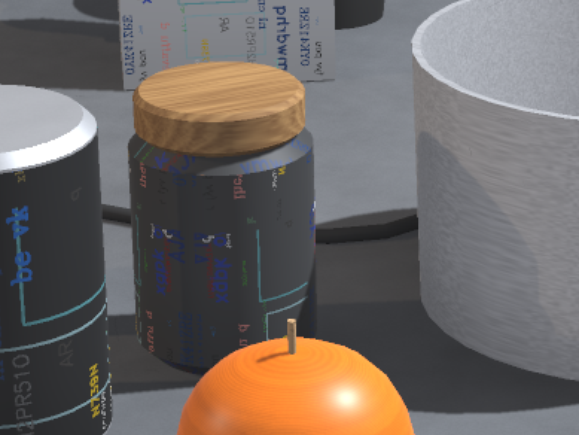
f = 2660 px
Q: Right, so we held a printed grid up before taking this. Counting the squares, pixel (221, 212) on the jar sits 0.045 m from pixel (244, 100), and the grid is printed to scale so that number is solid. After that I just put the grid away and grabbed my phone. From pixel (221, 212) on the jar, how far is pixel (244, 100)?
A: 0.045 m
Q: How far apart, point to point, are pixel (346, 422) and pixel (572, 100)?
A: 0.36 m
